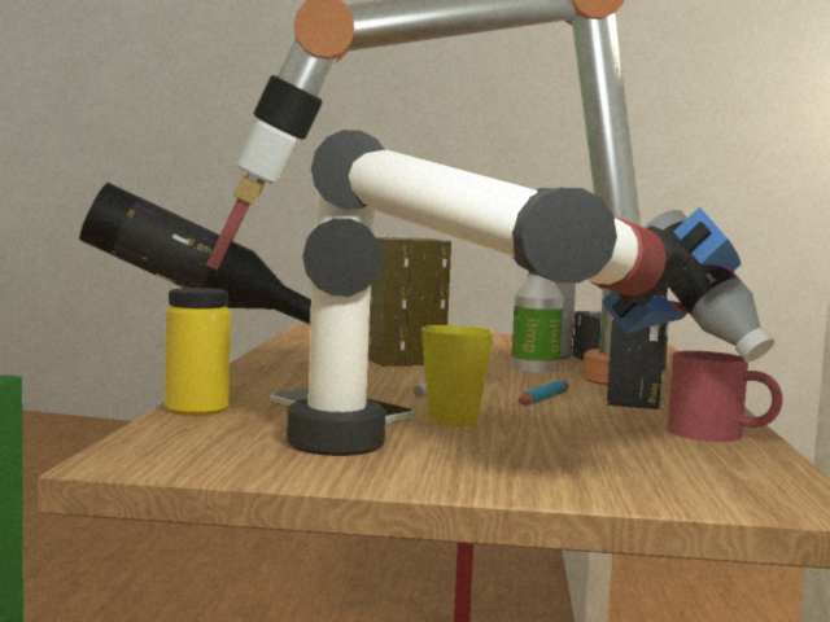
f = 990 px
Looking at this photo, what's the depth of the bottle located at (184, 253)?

Estimated at 113.5 cm.

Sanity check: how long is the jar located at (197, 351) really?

About 12.3 cm.

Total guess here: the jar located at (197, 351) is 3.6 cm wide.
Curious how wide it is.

6 cm or so.

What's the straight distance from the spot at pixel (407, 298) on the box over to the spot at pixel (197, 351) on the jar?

I get 39.6 cm.

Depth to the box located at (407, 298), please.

I'd estimate 128.2 cm.

